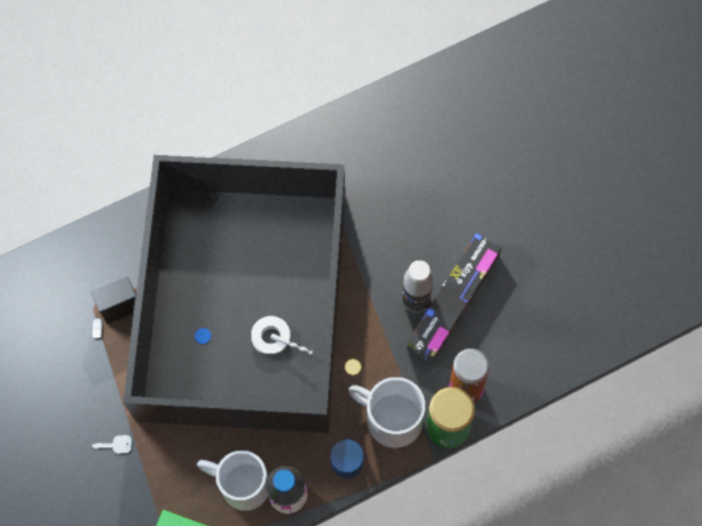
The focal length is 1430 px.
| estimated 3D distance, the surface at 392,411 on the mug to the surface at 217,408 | 0.28 m. |
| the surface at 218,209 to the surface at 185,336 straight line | 0.22 m. |
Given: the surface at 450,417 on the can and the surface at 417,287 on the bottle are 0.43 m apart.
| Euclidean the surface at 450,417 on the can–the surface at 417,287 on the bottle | 0.43 m. |
